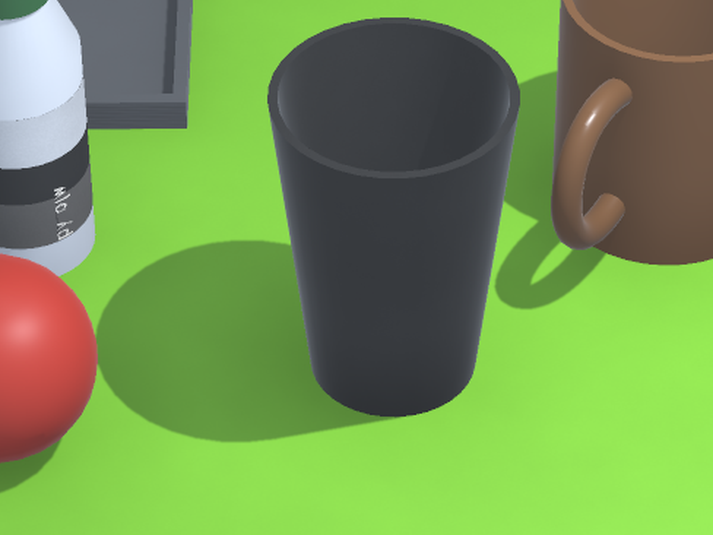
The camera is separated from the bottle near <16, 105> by 42.7 inches.
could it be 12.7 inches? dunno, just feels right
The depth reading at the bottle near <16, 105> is 42.7 inches.
